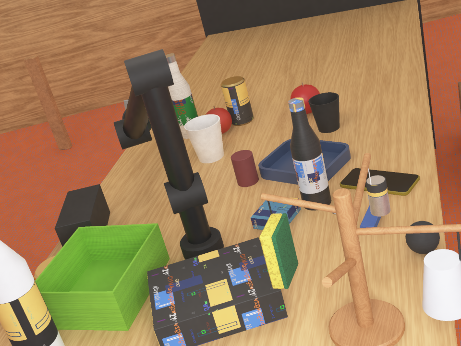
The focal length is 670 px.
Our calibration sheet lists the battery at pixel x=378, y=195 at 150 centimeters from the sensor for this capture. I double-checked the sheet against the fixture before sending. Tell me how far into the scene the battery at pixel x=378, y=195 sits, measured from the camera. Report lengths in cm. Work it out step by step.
Depth ≈ 150.0 cm (your figure)
Answer: 150.0 cm
